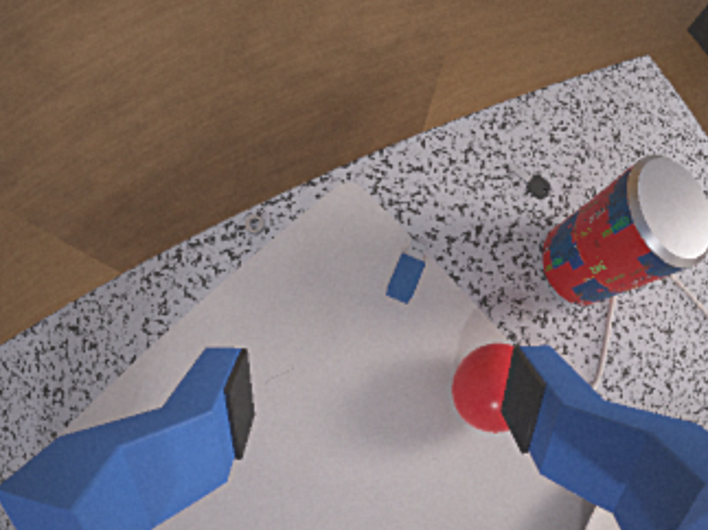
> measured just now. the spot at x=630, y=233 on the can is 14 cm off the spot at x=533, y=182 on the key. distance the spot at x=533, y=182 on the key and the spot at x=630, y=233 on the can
Based on your figure, 14 cm.
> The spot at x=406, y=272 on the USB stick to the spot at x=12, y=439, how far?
36.4 cm
